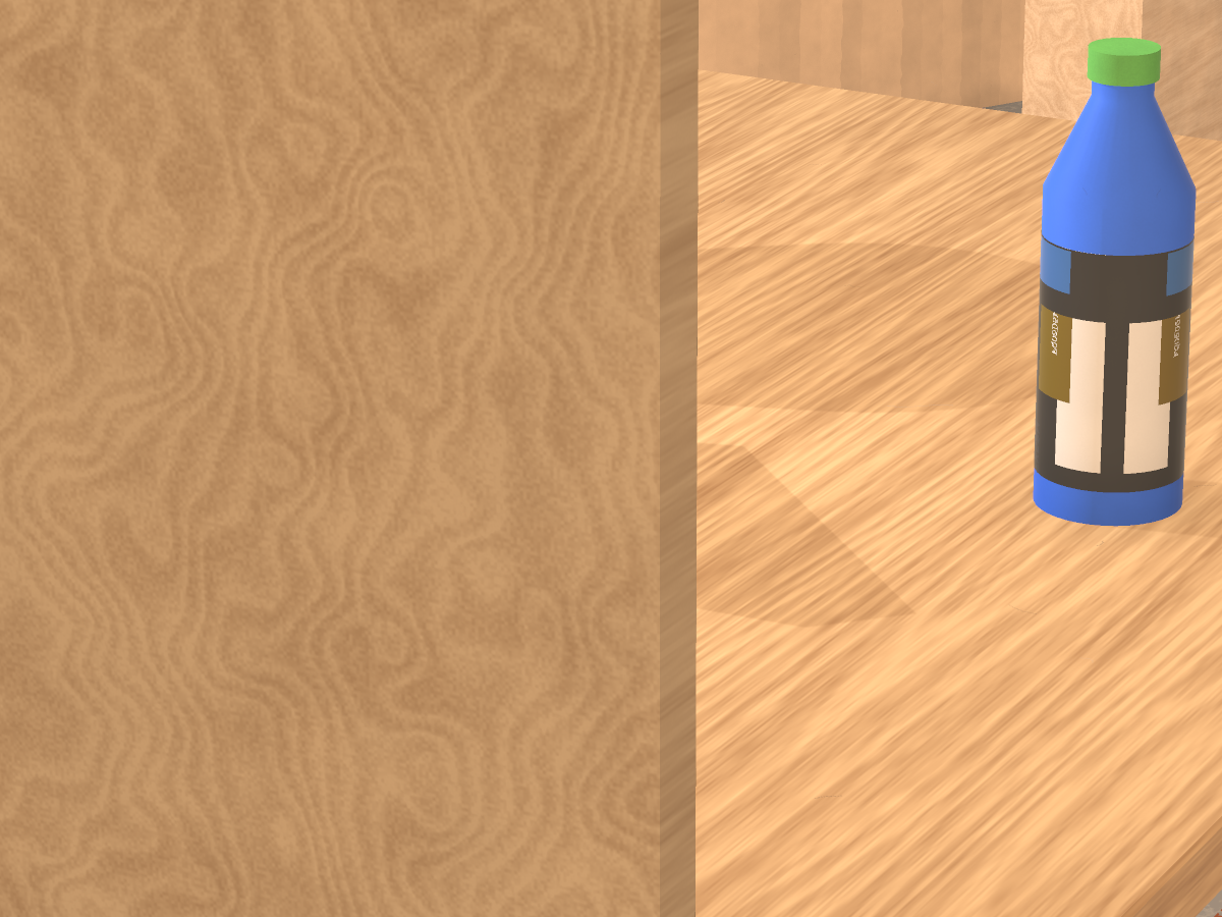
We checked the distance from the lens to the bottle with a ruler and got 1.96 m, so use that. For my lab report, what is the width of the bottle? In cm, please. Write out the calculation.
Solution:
Depth = 196.0 cm (given)
Edge pixels: (1040, 278), (1192, 284)
Apparent size = √((1192 − 1040)² + (284 − 278)²) = 152 px
Focal length ≈ 4370 px
Real size = depth × apparent size ÷ focal length = 196.0 × 152 ÷ 4370 = 6.8 cm
